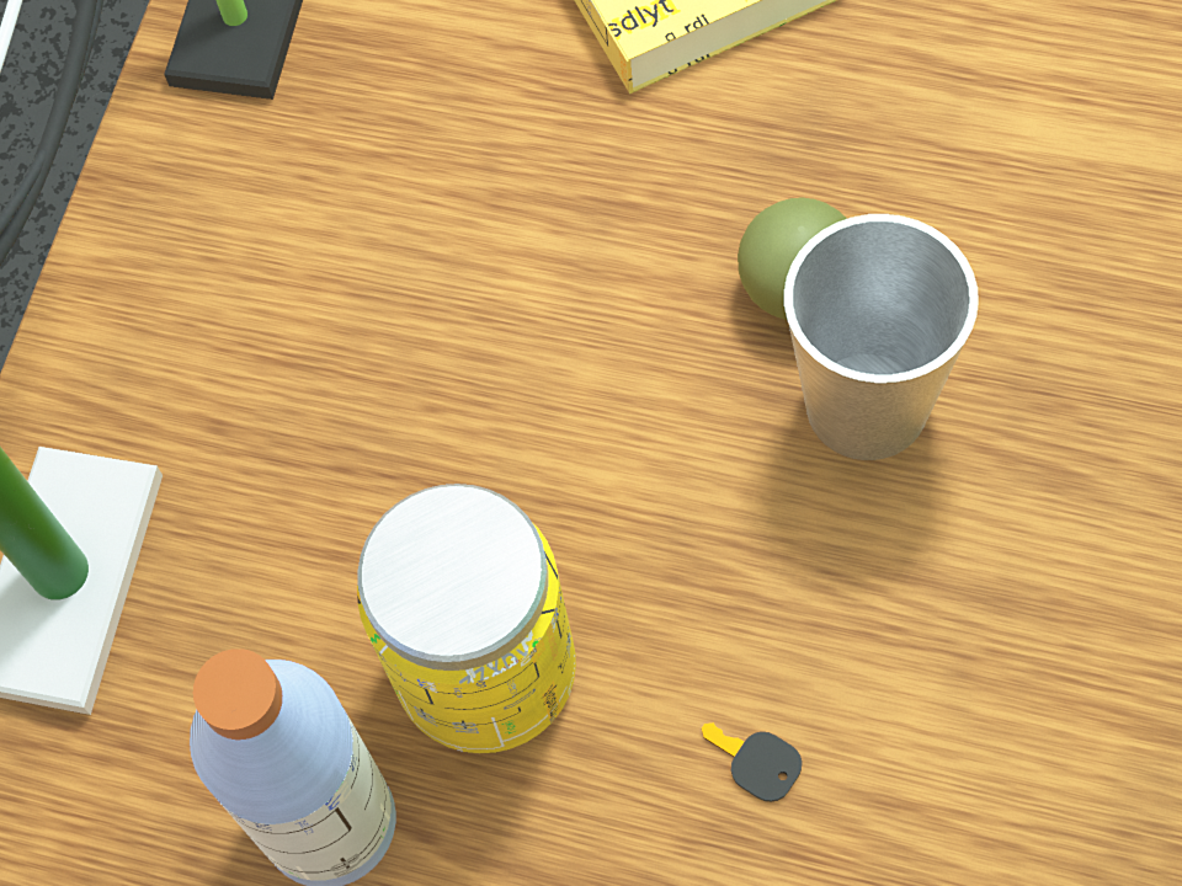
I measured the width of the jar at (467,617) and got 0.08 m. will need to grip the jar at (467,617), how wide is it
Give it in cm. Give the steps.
Real size ~ 8.0 cm (as stated)
No estimate is needed, so the answer is 8.0 cm.
